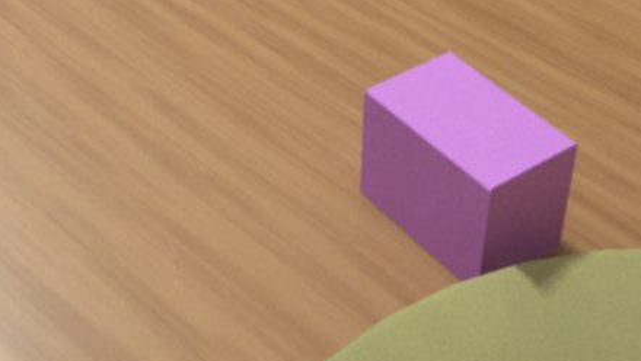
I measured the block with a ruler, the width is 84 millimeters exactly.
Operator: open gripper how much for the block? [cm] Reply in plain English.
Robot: For the block, the width is 8.4 centimeters.
